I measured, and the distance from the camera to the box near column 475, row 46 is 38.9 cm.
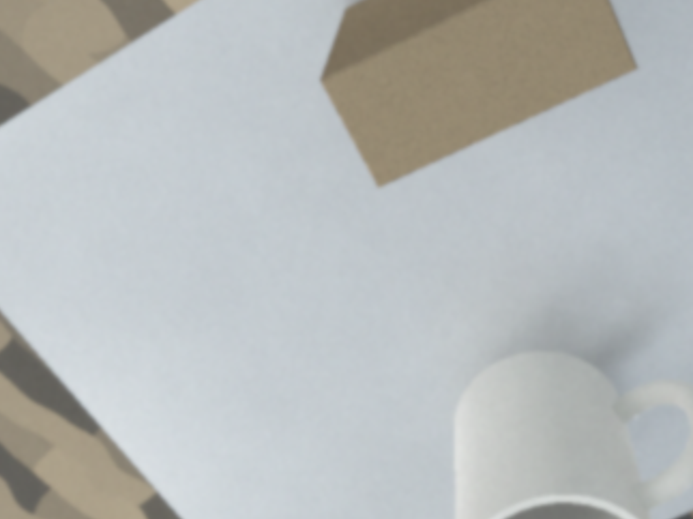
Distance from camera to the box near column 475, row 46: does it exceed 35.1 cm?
Yes.
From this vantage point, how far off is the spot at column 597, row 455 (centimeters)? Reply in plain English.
Depth: 48.3 cm.
